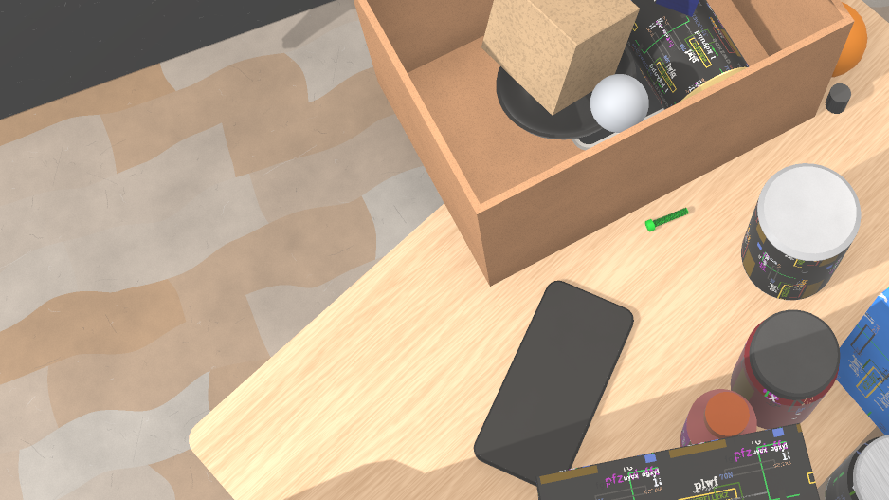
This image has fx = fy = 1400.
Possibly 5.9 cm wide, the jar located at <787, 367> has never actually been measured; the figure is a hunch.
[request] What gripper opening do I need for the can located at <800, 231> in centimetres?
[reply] 7.1 cm
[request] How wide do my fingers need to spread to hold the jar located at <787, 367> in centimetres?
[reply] 6.4 cm
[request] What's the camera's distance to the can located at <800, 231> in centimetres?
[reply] 99.3 cm
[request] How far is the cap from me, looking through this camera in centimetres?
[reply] 112.6 cm
